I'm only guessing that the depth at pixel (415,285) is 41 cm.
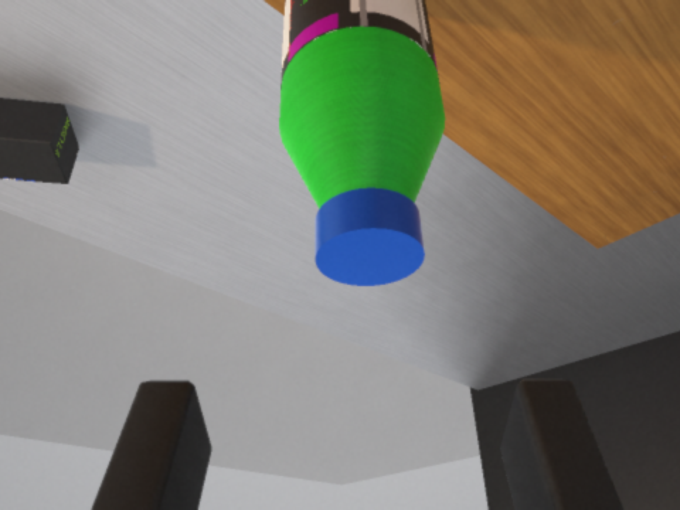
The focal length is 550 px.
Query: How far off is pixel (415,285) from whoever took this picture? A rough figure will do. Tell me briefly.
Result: 50 cm from the camera.
